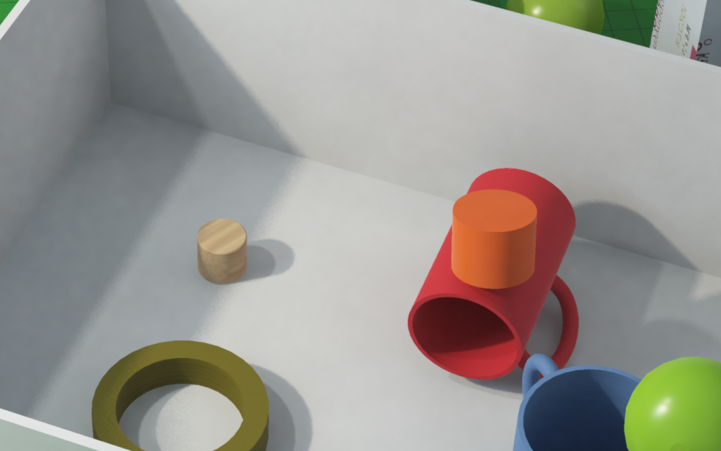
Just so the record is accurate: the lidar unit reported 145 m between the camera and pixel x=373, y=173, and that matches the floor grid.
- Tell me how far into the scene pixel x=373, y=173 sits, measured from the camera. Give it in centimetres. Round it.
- 145 m can't be right. It looks like about 145 cm.
